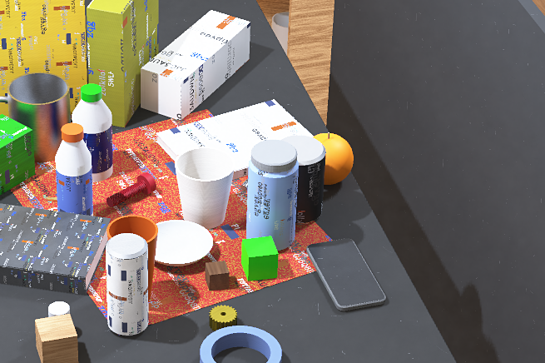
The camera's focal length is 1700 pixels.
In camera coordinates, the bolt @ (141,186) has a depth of 2.46m.
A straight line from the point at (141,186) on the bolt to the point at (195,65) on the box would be 0.27m long.
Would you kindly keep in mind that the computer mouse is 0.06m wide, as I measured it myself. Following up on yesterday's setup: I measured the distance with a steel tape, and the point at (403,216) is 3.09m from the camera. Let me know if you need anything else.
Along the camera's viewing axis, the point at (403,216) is 3.09m out.
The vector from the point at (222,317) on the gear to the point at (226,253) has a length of 0.16m.
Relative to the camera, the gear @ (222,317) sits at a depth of 2.23m.
